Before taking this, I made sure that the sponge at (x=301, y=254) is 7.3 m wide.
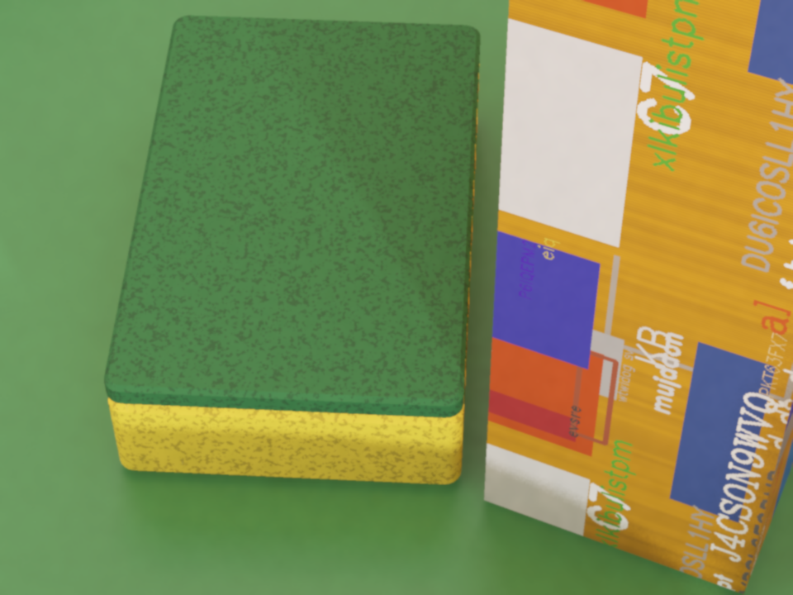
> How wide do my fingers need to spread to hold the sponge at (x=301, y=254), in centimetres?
It looks closer to 7.3 cm, so I'd double-check that 7.3 m.
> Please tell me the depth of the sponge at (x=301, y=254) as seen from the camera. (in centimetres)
41.4 cm
